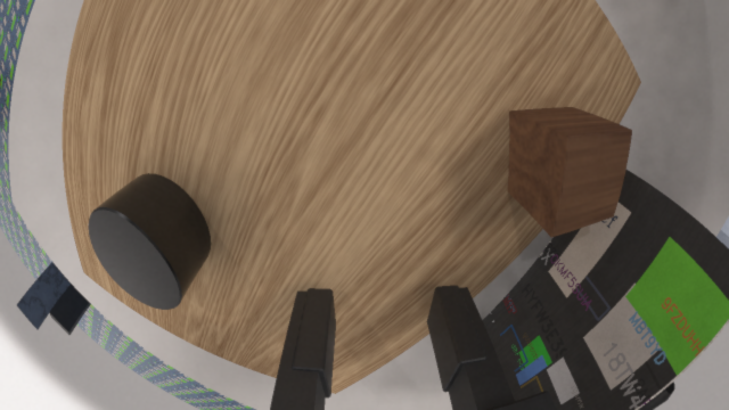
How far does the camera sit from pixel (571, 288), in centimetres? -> 8.3 cm
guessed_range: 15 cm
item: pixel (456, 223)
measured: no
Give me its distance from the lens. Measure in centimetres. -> 9.6 cm
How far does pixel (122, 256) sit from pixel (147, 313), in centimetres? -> 11.2 cm
